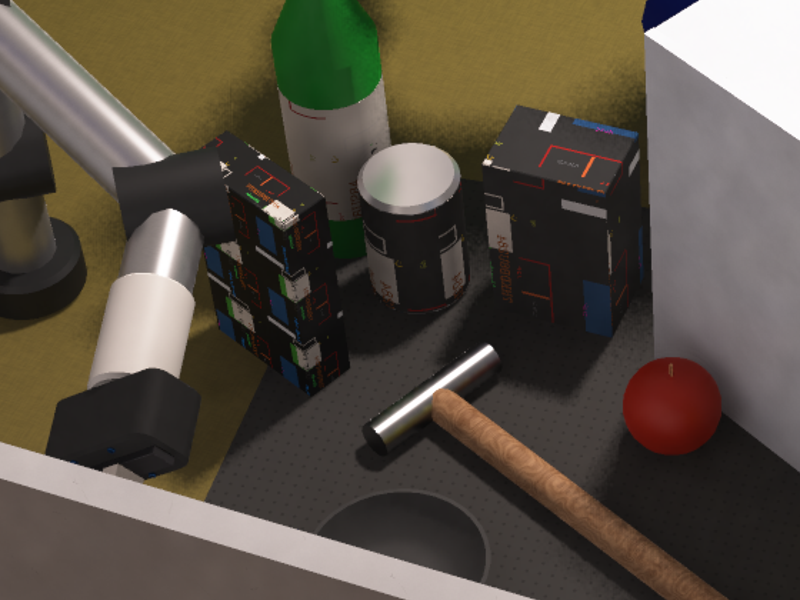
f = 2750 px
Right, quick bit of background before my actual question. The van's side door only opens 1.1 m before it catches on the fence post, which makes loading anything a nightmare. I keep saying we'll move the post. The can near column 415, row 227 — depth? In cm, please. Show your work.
Real size ≈ 7.3 cm
Opposite edges: (364, 235), (464, 221)
Apparent size = √((464 - 364)² + (235 - 221)²) = 101 px
Depth = focal length × real size / apparent size = 2750 × 7.3 / 101 = 198.8 cm
